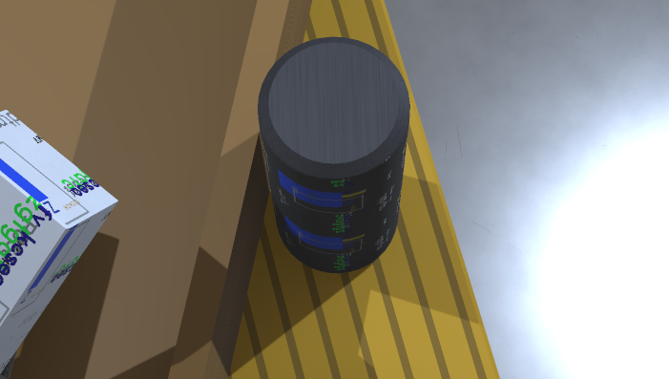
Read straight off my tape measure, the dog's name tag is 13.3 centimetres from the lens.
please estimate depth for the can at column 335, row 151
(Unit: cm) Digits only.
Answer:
46.5
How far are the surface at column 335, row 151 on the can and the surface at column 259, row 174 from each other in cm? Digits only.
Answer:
9.5
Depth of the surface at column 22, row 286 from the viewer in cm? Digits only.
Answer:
43.6
